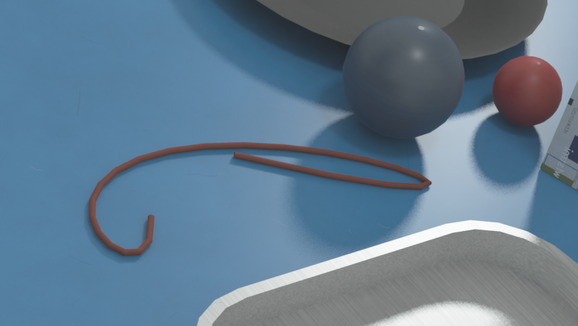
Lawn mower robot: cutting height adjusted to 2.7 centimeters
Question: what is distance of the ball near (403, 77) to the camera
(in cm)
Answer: 102.8 centimeters

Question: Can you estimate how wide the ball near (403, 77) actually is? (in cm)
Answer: 6.5 centimeters

